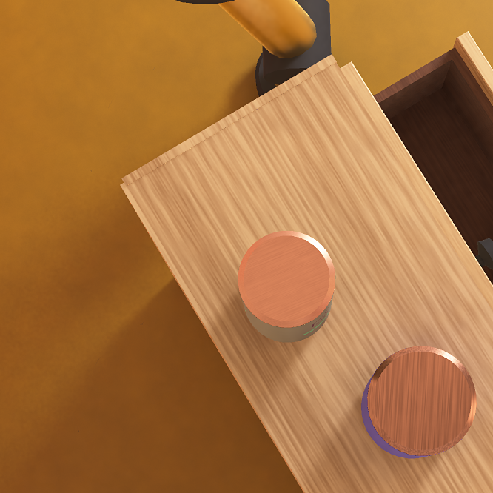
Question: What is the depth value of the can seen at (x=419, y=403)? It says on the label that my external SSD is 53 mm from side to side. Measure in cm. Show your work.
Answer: True size: about 7.9 cm
Endpoints: (361, 413), (474, 390)
Size in pixels = sqrt((474 - 361)^2 + (413 - 390)^2) = 115 px
Focal length: about 1610 px
Distance from the camera = focal length * true size / size in pixels = 1610 * 7.9 / 115 = 110.6 cm
